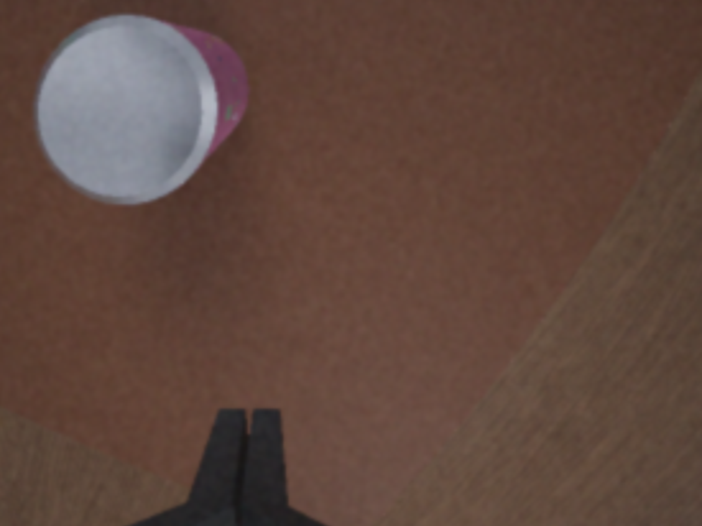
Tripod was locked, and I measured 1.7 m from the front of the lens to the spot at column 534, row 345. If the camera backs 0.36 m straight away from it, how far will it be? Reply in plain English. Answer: Going by the figure you gave, it's 2.06 m.
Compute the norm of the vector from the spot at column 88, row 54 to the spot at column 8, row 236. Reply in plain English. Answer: Taking depth into account, the spot at column 88, row 54 and the spot at column 8, row 236 are 0.244 m apart.
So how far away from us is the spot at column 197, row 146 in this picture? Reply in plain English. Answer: The spot at column 197, row 146 has a depth from the camera of 0.212 m.
